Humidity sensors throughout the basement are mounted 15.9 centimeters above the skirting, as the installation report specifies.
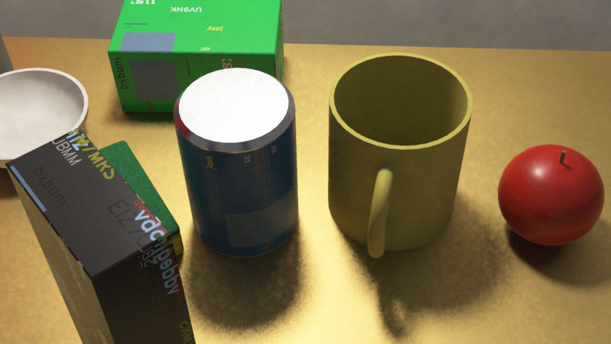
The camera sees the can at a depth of 46 centimeters.
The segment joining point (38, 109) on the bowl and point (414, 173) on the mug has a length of 32.1 centimeters.
